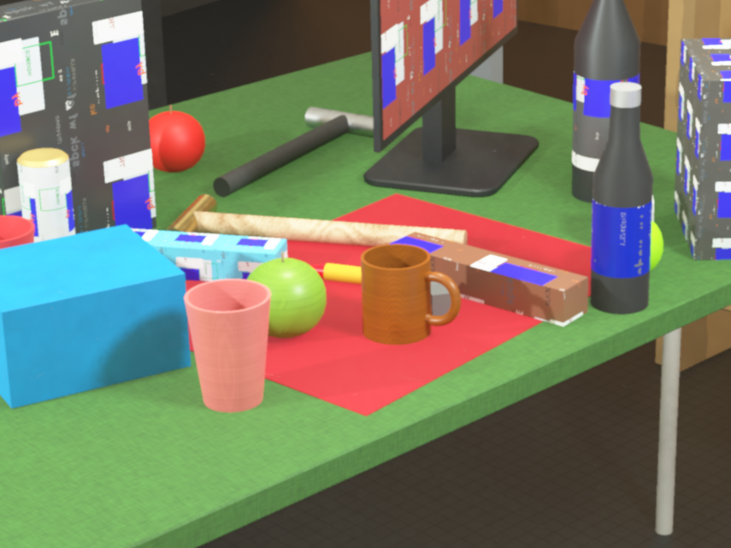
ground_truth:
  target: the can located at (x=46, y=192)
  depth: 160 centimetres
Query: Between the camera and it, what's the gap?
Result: 160 centimetres
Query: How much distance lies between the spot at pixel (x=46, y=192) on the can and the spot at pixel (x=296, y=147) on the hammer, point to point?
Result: 36 centimetres
